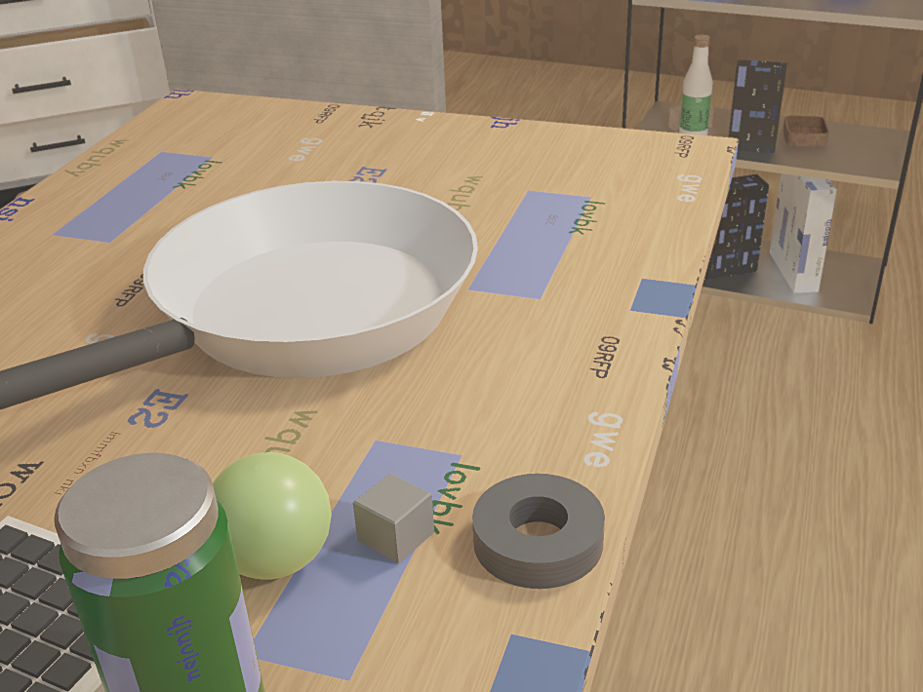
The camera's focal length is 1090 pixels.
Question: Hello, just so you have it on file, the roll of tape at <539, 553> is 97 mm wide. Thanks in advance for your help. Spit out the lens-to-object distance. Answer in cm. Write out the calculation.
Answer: Physical size = 9.7 cm (as stated)
Endpoints: (473, 531), (603, 531)
Apparent size = 603 - 473 = 130 px
Depth = focal length · physical size / apparent size = 1090 · 9.7 / 130 = 81.3 cm
